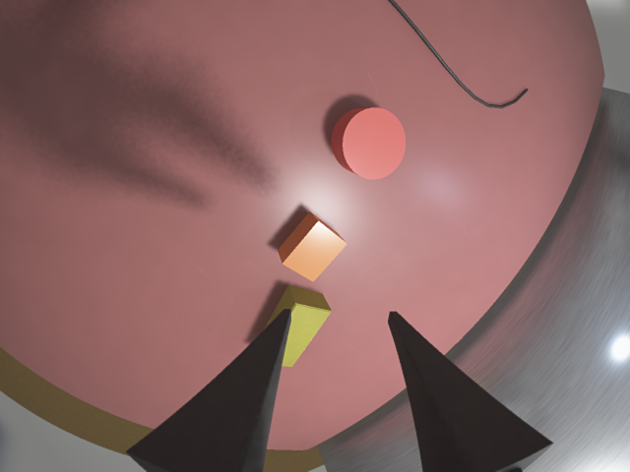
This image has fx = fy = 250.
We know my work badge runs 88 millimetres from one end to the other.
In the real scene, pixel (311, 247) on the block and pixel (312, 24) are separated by 182 millimetres, point to point.
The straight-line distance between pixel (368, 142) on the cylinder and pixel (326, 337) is 231 millimetres.
